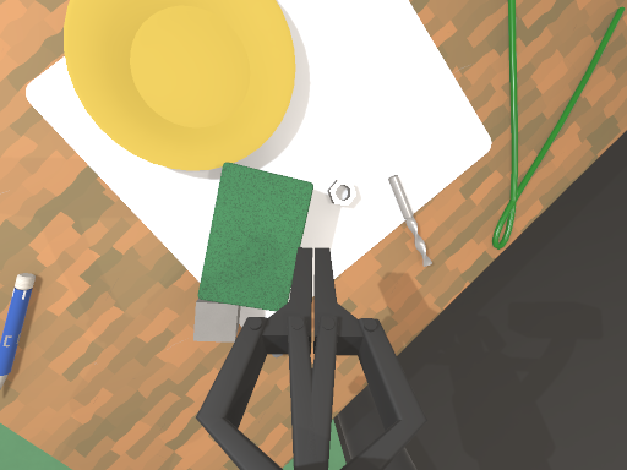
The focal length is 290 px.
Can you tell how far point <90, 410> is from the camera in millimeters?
about 232 mm

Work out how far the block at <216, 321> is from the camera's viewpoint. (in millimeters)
about 207 mm

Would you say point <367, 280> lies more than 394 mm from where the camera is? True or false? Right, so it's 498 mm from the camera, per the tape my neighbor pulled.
true

